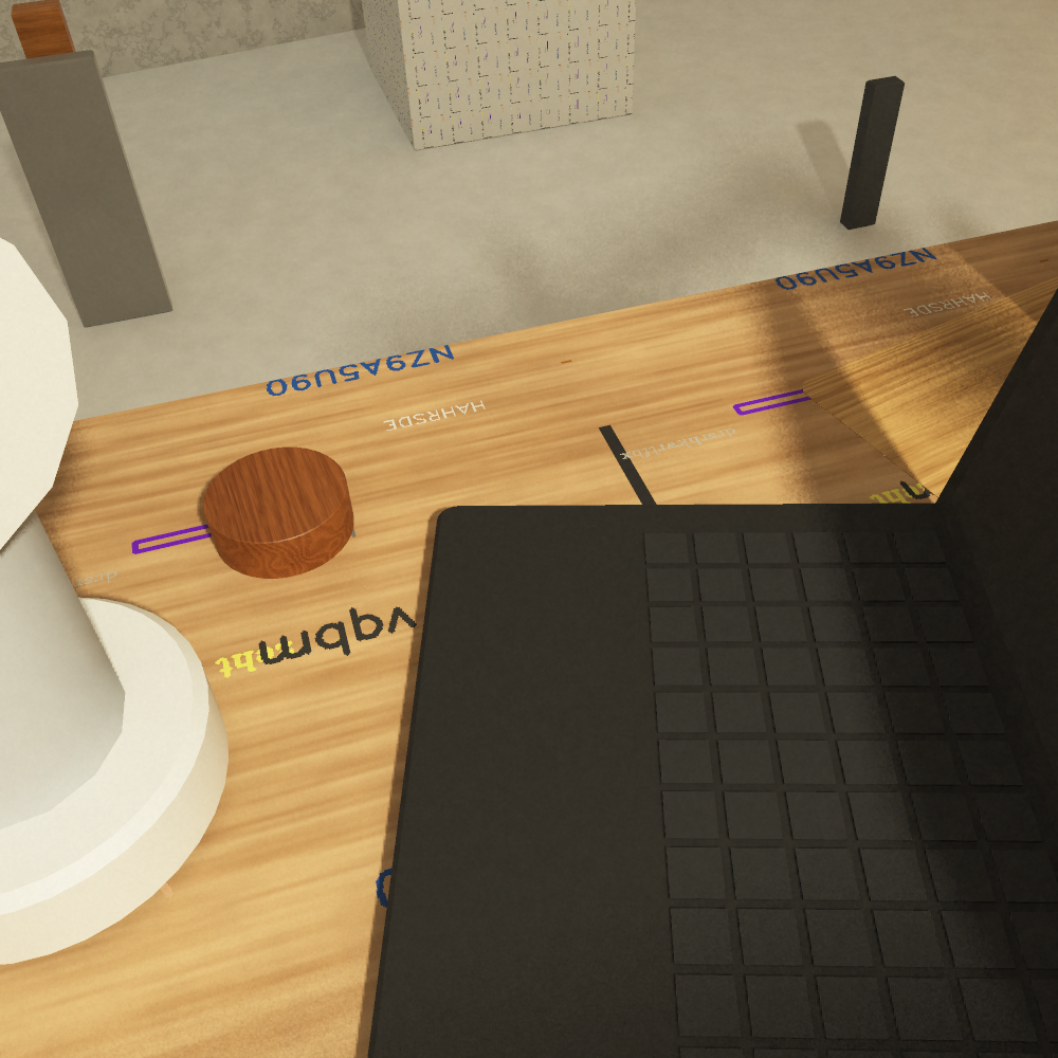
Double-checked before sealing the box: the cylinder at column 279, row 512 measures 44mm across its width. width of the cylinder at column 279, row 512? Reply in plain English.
According to the information above, 44mm.
